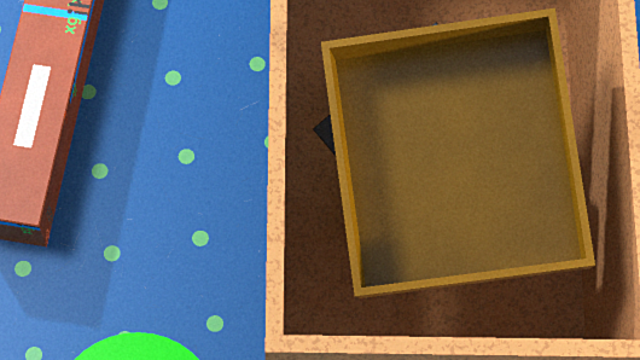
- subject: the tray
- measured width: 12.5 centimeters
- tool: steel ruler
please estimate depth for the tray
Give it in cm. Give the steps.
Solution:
Actual size = 12.5 cm (from the question)
Endpoints: (339, 169), (574, 138)
Size in pixels = √((574 − 339)² + (169 − 138)²) = 237 px
Focal length ≈ 1740 px
Distance from the camera = focal length × actual size ÷ size in pixels = 1740 × 12.5 ÷ 237 = 91.8 cm
